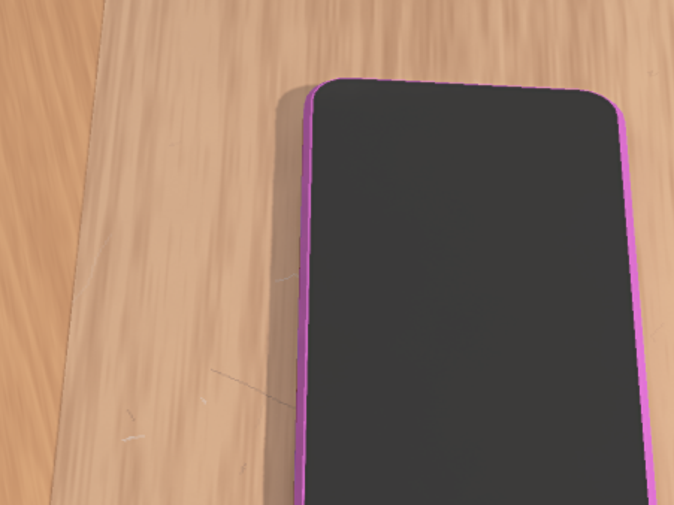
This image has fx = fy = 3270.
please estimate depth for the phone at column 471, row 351 0.7 m
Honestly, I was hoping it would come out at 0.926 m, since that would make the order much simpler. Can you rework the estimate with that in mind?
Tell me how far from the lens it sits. 0.7 m
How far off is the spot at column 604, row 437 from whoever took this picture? 0.684 m
